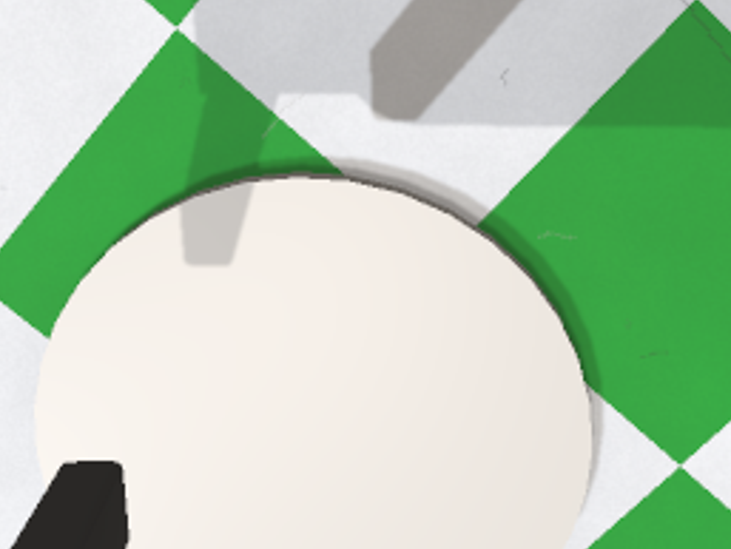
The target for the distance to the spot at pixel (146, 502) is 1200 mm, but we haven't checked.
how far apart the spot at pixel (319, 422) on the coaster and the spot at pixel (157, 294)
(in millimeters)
roughly 36 mm
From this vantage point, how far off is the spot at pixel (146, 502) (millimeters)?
roughly 202 mm
